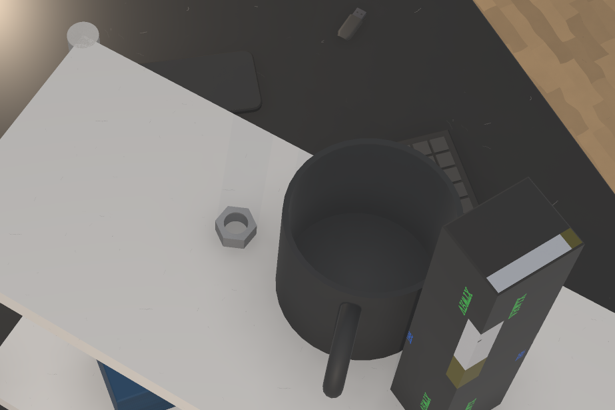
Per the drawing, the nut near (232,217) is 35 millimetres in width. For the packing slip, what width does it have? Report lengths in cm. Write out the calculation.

Actual span ≈ 3.5 cm (from the question)
So the width is 3.5 cm.
